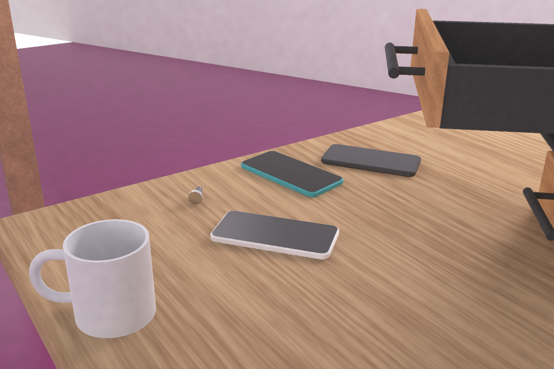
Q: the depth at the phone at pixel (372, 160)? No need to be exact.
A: It's about 93 centimetres away.
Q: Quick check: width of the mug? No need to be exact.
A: Around 11 centimetres across.
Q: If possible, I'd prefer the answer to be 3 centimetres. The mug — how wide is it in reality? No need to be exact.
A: 11 centimetres or so.
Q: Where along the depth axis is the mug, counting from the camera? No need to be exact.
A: 55 centimetres.
